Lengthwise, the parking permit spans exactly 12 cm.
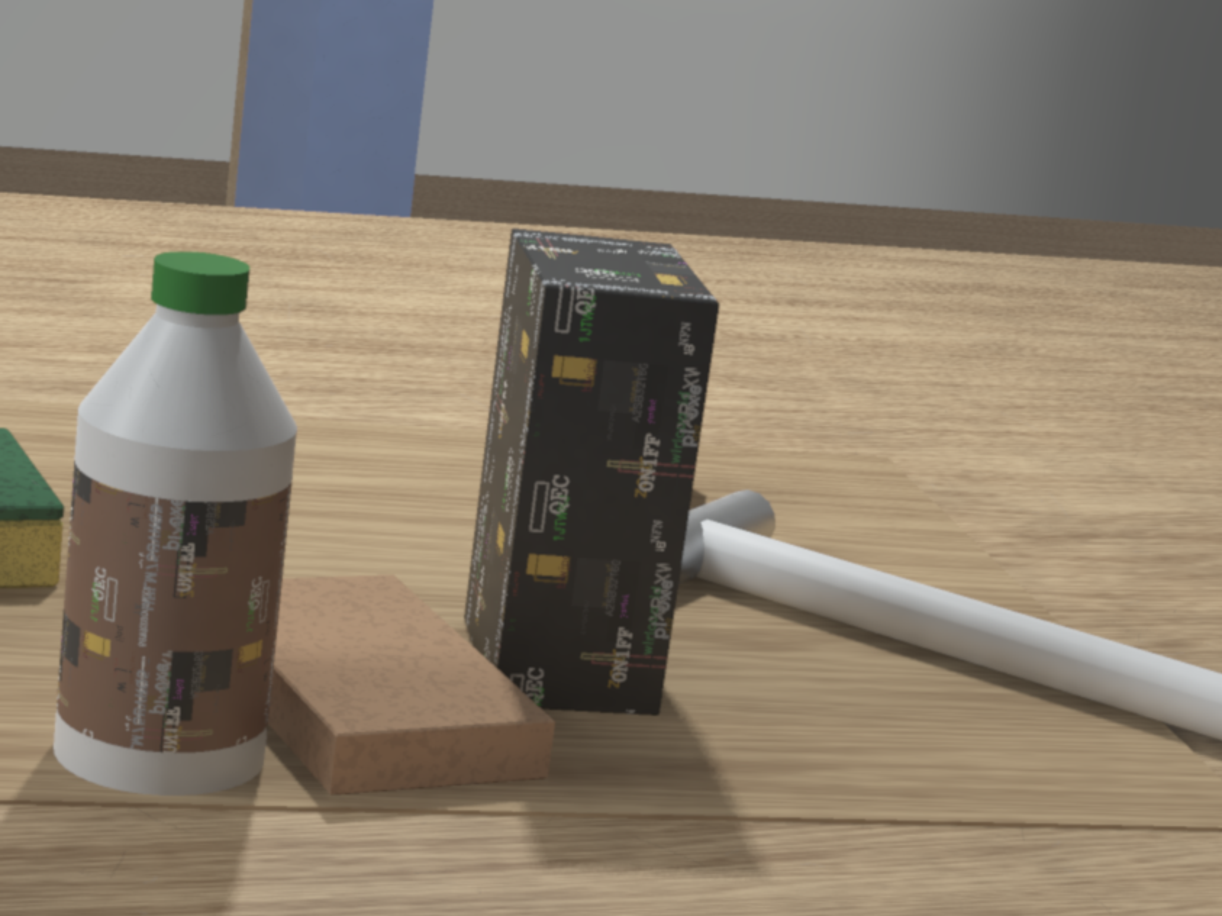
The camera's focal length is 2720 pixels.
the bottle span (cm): 17.4
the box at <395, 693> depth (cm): 93
